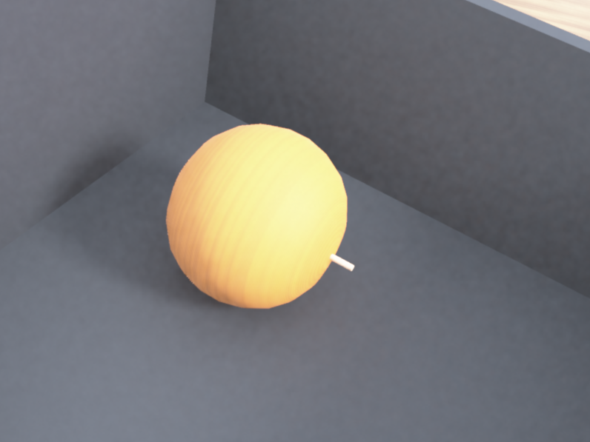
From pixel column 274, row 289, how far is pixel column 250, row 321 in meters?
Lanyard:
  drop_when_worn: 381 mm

Straight line: 0.039 m.

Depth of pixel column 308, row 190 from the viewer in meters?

Looks like 0.282 m.

